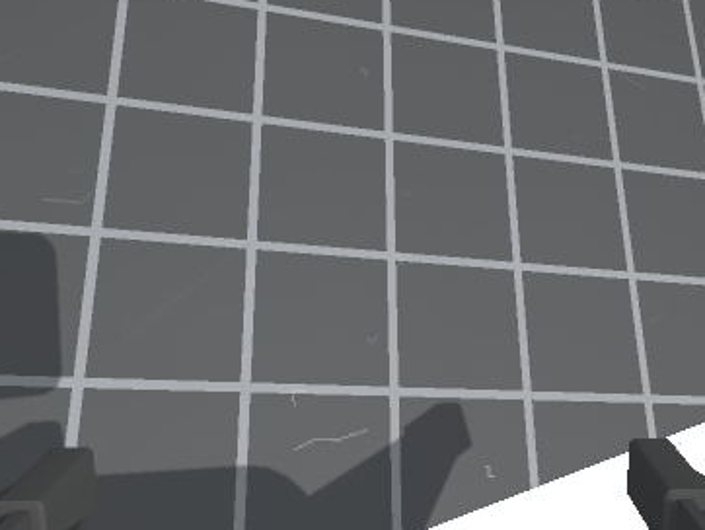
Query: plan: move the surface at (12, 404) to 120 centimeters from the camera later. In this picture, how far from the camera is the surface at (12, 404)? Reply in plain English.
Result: About 14 centimeters from the camera.
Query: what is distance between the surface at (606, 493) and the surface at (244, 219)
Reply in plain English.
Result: I'd say 9 centimeters.
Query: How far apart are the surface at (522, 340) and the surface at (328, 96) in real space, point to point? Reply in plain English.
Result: Estimated: 7 centimeters.
